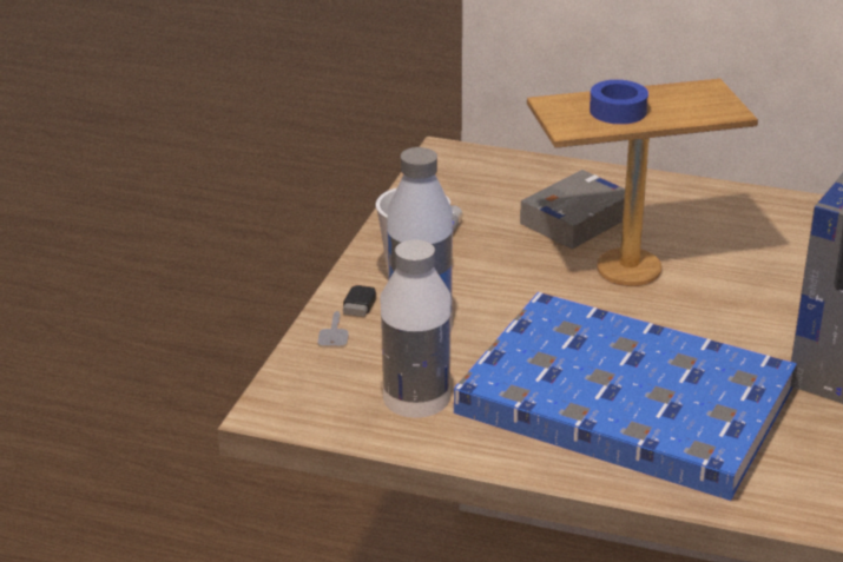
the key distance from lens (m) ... 1.3
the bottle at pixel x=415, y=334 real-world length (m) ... 0.15
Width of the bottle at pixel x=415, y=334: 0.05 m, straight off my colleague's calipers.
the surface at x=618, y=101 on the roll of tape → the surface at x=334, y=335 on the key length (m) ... 0.3
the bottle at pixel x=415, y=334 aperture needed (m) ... 0.05
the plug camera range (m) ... 1.25
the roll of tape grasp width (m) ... 0.05
